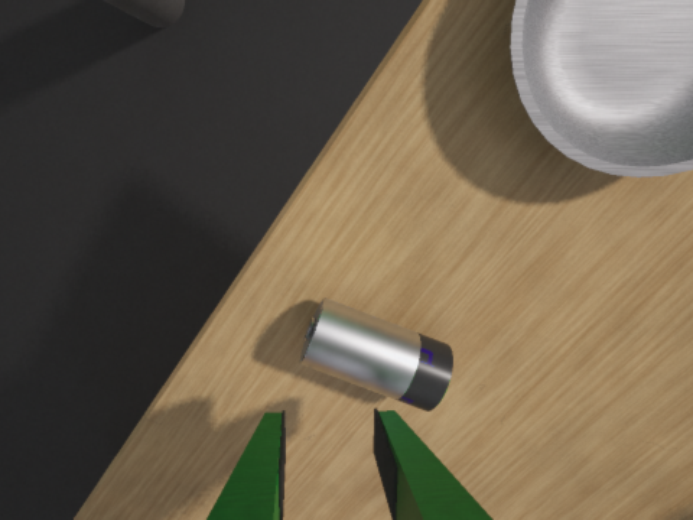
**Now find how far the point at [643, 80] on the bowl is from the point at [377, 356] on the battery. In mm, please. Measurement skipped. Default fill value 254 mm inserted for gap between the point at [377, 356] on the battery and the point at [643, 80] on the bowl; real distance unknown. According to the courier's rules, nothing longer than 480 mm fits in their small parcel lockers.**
120 mm

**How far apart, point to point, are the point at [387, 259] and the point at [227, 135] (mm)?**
666 mm

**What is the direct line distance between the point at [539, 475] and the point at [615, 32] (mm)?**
171 mm

